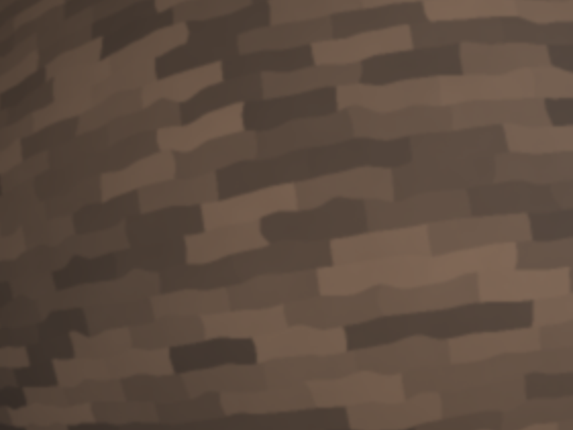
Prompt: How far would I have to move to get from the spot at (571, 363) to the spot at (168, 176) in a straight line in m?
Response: 0.229 metres.

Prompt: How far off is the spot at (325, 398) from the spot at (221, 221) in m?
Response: 0.103 metres.

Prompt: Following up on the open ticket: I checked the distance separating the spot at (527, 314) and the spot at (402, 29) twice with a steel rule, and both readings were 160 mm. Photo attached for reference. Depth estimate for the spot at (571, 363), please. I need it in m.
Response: 0.181 metres.

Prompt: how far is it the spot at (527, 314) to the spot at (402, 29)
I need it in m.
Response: 0.16 metres.

